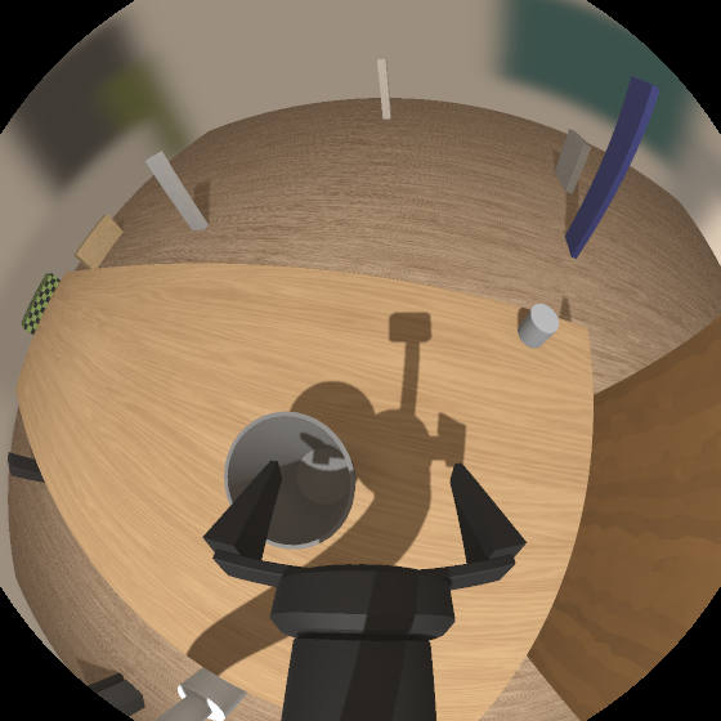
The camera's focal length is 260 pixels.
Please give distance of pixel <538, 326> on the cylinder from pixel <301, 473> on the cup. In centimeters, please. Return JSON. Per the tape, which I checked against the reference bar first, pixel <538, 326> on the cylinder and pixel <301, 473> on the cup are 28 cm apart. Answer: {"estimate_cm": 28}
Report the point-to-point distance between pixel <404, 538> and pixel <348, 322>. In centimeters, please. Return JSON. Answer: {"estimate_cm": 23.4}
